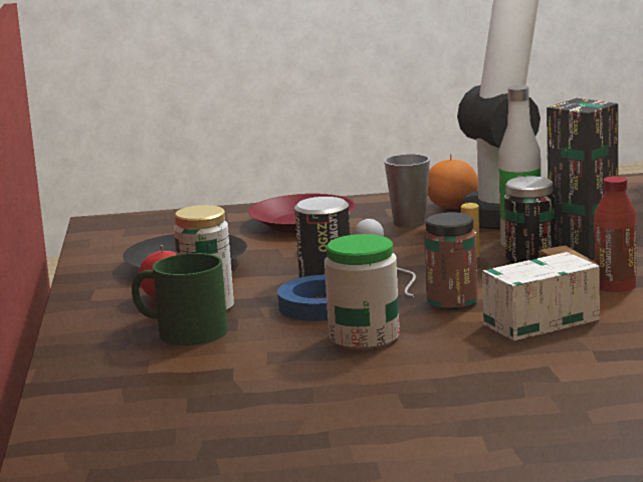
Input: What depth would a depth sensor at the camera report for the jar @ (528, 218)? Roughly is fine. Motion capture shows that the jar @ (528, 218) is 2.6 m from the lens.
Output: 2.6 m
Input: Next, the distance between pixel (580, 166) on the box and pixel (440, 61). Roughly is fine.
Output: 3.2 m
